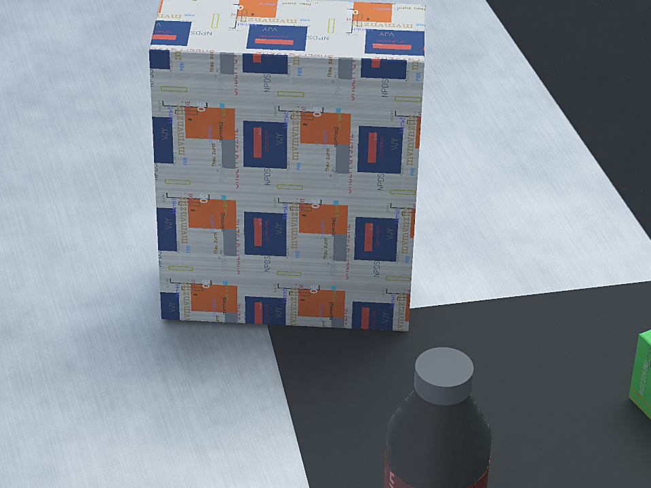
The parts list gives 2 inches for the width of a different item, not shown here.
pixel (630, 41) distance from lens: 122 inches
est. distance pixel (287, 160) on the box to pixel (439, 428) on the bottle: 9 inches
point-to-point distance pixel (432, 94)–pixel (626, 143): 58 inches
